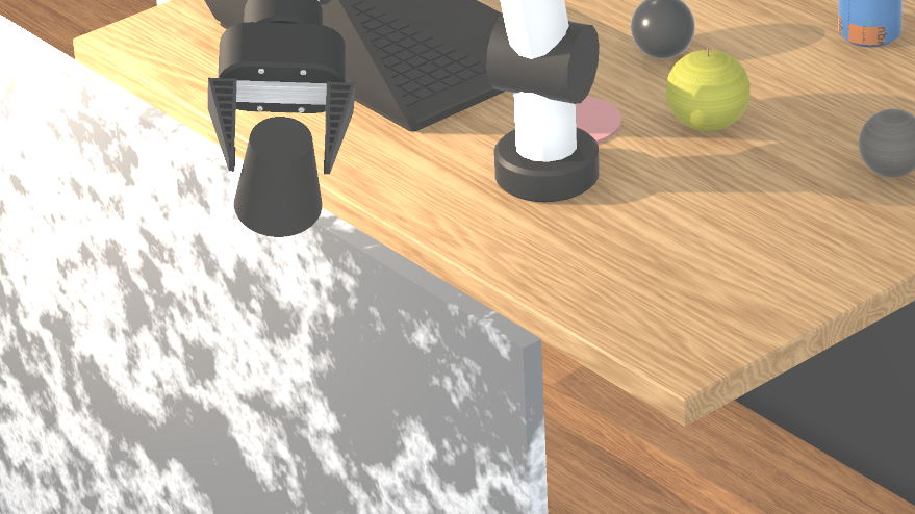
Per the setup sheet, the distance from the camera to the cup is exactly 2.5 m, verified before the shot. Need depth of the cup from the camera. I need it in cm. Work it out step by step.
Depth: about 250.0 cm (your figure)
No estimate is needed, so the answer is 250.0 cm.
